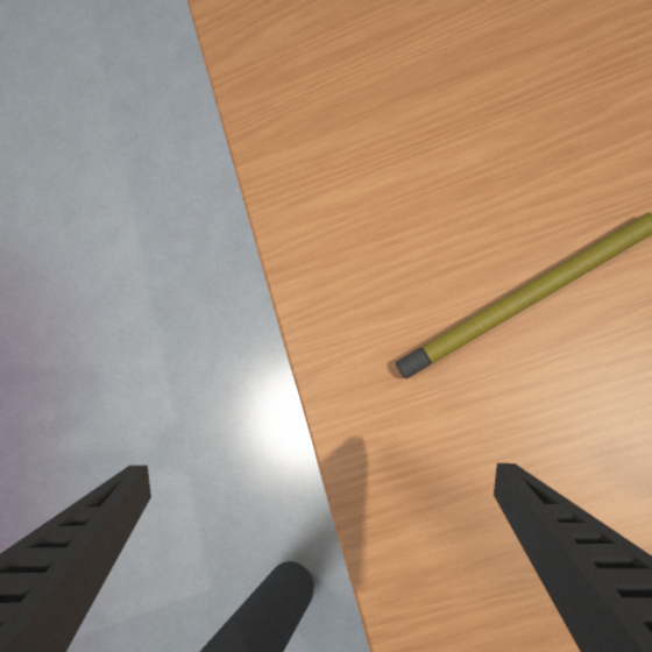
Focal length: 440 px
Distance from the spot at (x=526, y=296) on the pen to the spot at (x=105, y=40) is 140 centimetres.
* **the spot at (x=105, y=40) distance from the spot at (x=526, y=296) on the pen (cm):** 140
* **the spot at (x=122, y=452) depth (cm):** 93
